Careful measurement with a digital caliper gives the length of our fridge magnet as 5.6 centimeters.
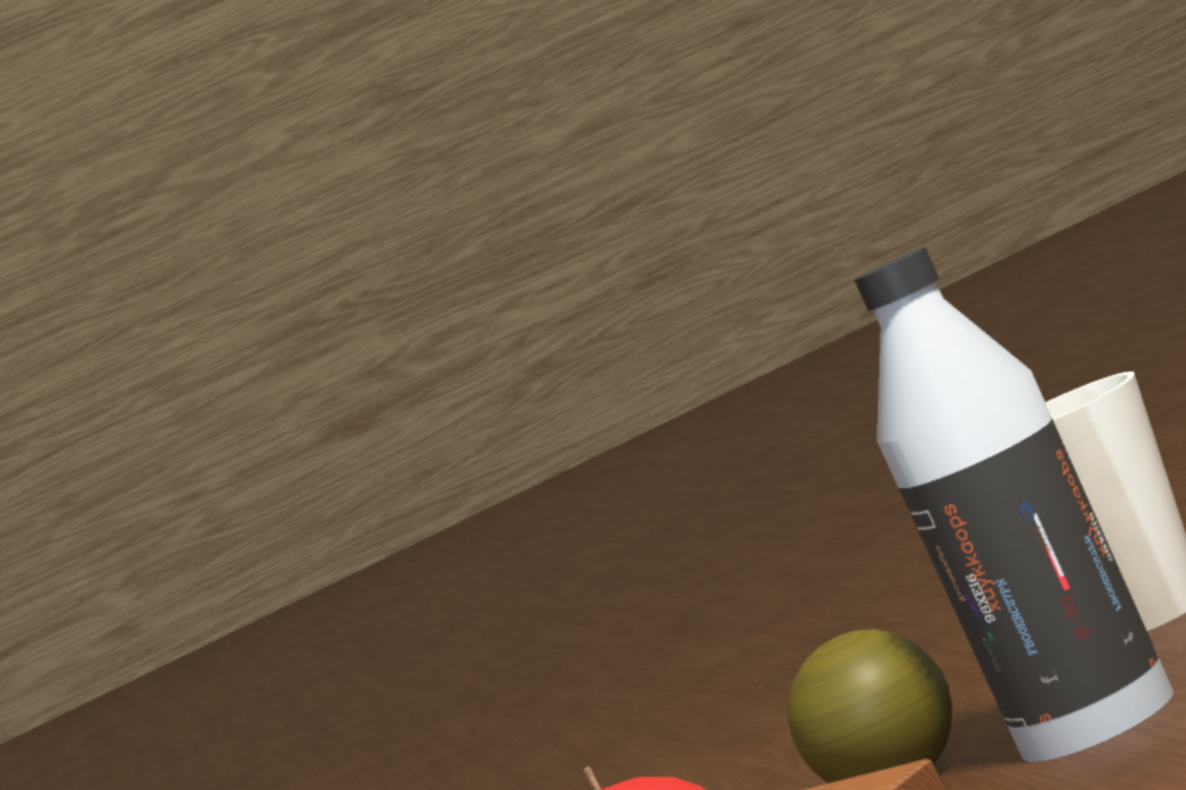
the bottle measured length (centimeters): 19.8
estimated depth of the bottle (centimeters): 110.7
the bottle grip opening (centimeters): 6.4
